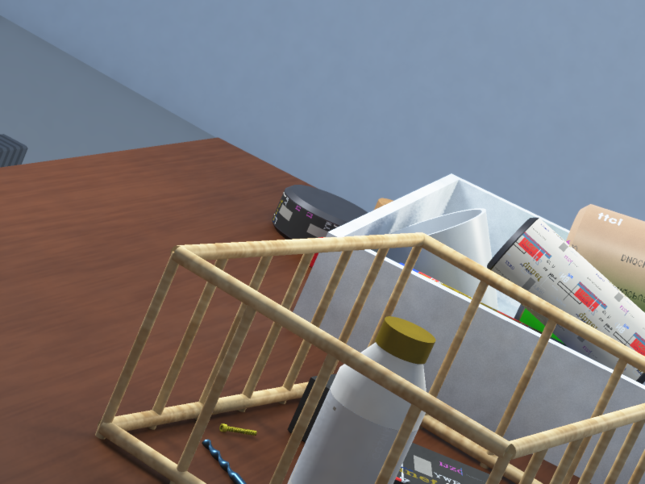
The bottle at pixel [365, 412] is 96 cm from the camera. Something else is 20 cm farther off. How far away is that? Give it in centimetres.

116

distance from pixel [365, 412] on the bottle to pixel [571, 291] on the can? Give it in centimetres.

31.1

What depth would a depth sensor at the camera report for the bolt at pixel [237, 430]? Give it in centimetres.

105.3

